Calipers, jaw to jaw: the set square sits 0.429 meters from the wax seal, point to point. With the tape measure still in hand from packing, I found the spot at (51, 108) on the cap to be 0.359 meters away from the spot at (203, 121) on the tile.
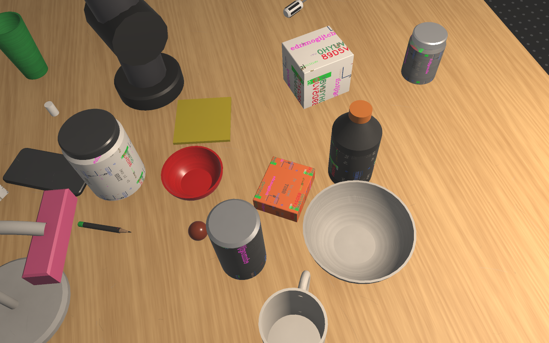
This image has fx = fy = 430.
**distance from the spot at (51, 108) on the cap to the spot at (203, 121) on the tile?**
0.359 meters

